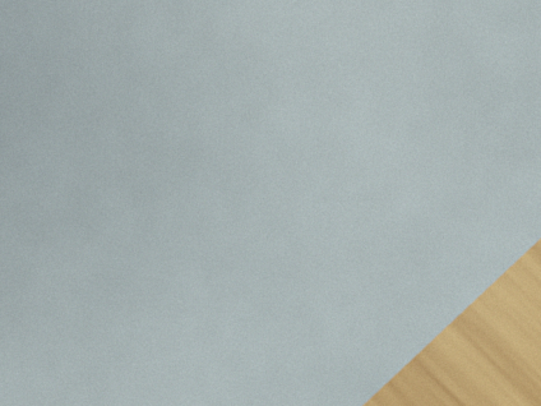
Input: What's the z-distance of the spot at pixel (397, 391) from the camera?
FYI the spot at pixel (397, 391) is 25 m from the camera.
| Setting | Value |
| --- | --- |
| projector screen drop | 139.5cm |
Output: That 25 m doesn't fit this picture. I'd estimate 25cm.
